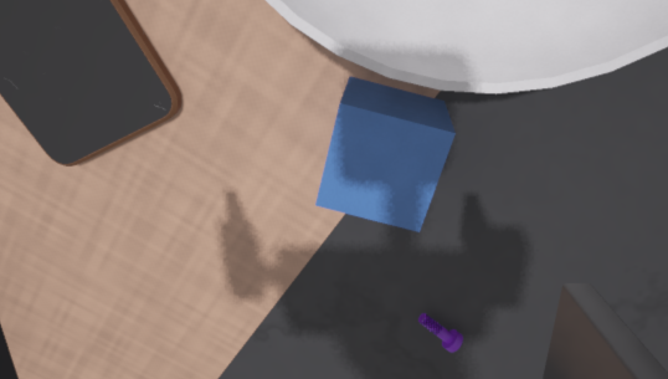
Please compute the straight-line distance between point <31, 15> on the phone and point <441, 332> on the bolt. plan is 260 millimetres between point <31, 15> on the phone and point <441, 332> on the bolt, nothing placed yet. As the crow flies, point <31, 15> on the phone to point <441, 332> on the bolt is 238 millimetres.
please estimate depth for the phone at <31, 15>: Relative to the camera, the phone at <31, 15> sits at a depth of 202 millimetres.
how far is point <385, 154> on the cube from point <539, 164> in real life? The segment joining point <385, 154> on the cube and point <539, 164> has a length of 84 millimetres.
